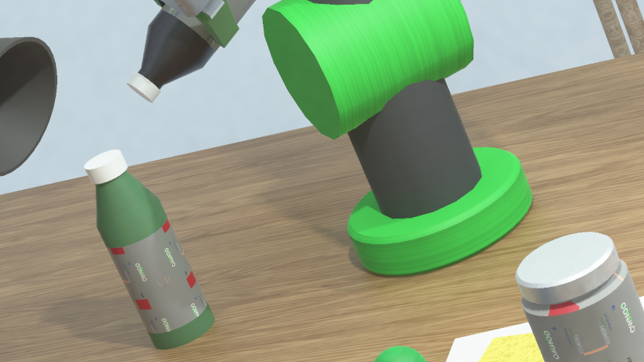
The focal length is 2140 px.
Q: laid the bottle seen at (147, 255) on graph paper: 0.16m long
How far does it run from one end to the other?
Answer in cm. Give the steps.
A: Physical span = 16.0 cm, as given
So the length is 16.0 cm.
